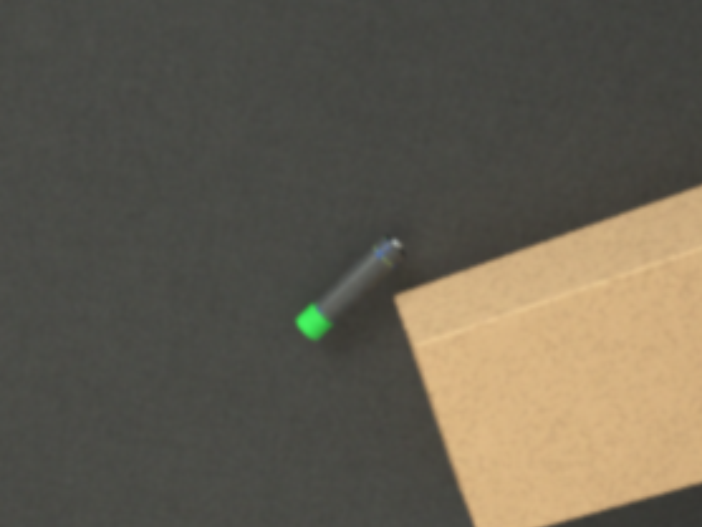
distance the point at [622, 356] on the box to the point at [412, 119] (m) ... 0.102
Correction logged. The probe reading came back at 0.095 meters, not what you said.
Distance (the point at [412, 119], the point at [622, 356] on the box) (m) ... 0.095
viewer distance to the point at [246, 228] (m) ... 0.227
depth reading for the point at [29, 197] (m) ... 0.212
